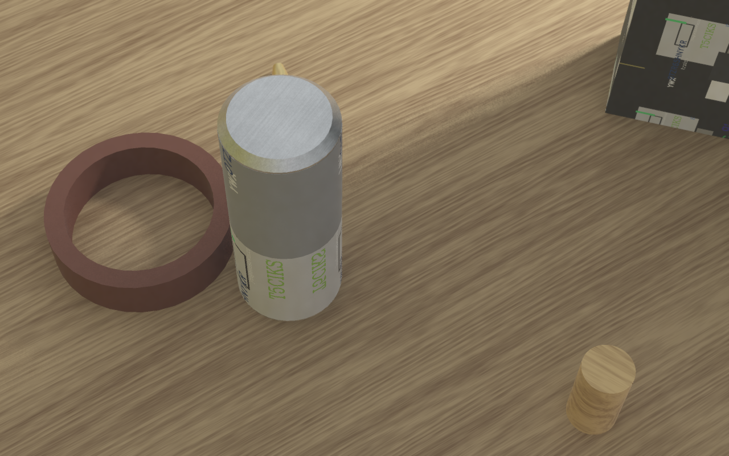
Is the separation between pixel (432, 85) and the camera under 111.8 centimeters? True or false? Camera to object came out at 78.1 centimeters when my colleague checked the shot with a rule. True.
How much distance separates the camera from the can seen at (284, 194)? 57.7 centimeters.
